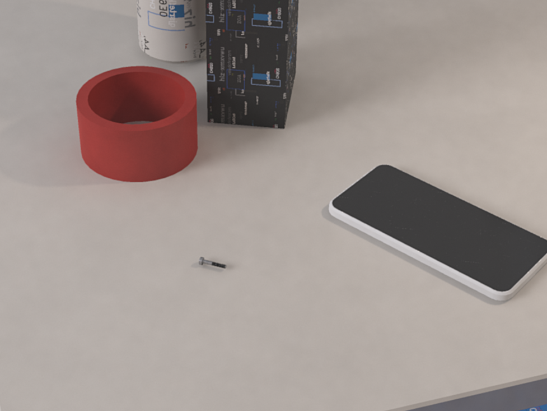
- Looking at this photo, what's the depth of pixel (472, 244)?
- 0.829 m
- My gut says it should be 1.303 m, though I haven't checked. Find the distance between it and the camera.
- 0.829 m
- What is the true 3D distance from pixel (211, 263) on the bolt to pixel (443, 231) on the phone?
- 0.172 m
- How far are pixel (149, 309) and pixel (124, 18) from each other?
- 0.405 m
